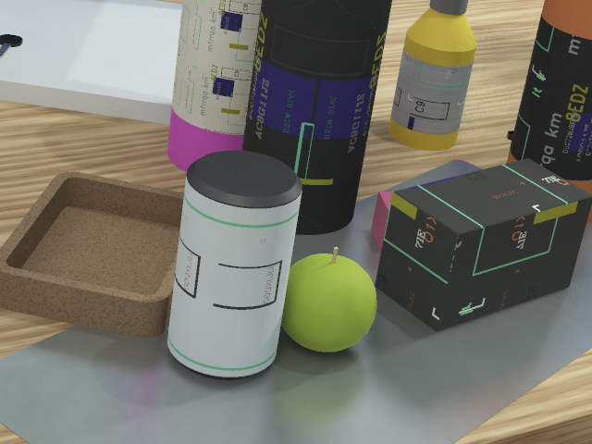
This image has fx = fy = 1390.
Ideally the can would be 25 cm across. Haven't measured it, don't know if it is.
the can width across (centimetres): 6
